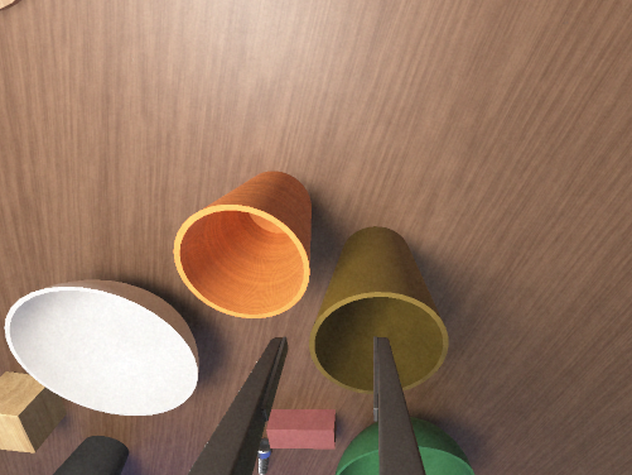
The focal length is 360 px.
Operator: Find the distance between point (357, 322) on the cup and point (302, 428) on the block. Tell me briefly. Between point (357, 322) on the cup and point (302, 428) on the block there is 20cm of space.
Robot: Straight line: 20cm.
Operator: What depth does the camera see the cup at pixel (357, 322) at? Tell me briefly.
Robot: That's 29.3cm.
